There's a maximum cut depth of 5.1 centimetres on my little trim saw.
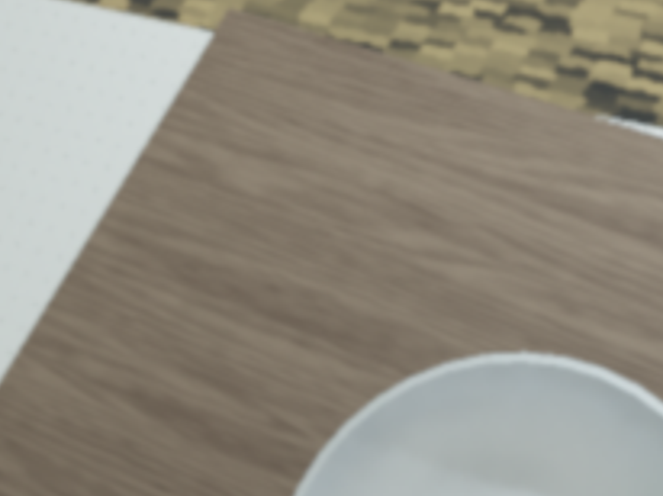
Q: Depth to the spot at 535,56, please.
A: 154.9 centimetres
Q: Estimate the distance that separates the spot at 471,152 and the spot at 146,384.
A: 17.8 centimetres
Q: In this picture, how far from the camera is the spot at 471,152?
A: 48.9 centimetres
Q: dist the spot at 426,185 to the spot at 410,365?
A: 8.7 centimetres
